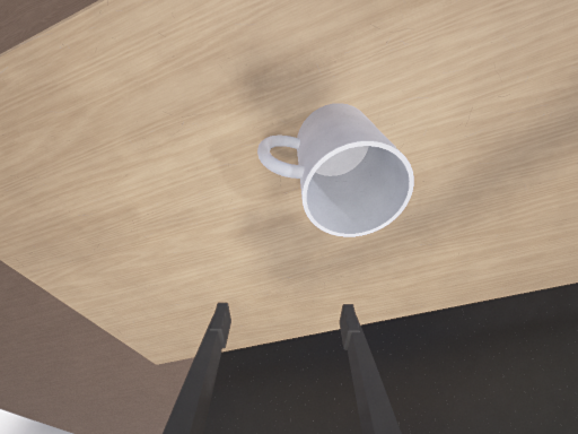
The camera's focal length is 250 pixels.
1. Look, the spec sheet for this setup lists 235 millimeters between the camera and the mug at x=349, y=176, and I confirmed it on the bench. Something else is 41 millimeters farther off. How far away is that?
276 millimeters.
